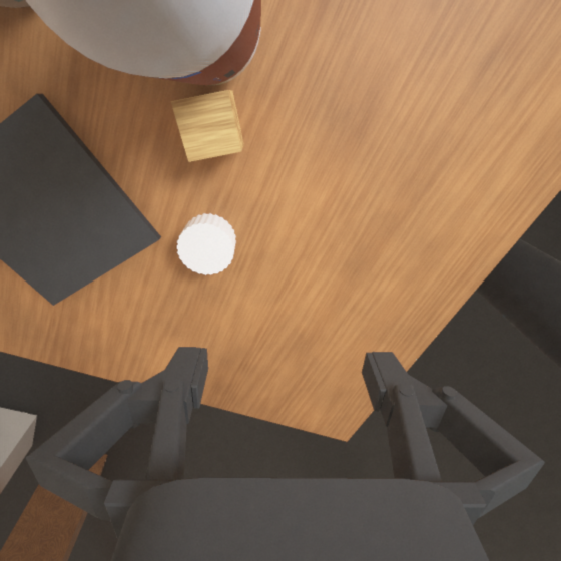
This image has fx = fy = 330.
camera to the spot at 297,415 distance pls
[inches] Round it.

around 13 inches

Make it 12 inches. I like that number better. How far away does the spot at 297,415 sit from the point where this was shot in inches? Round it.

around 13 inches

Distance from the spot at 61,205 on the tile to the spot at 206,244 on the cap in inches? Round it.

around 4 inches

